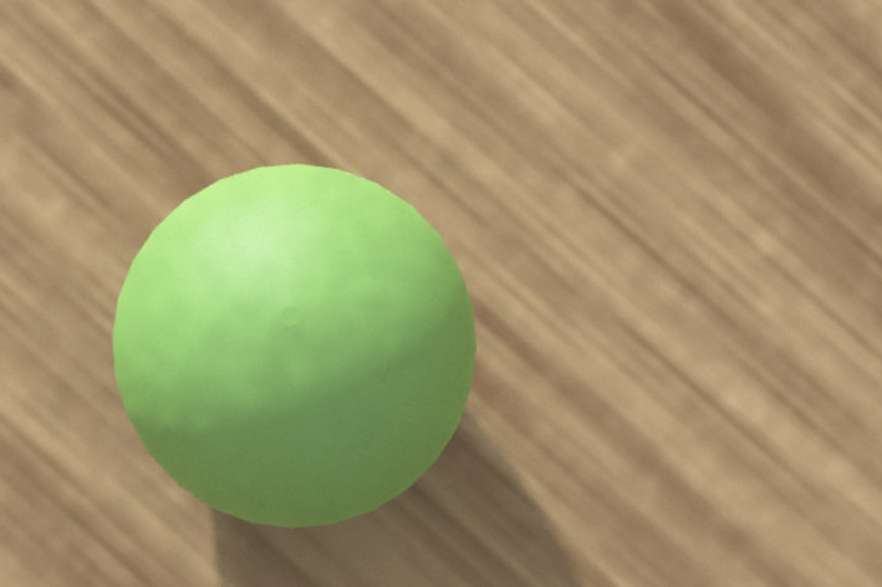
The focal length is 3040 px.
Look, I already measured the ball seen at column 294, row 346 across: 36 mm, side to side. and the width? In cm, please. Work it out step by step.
True size ≈ 3.6 cm (your figure)
No estimate is needed, so the answer is 3.6 cm.
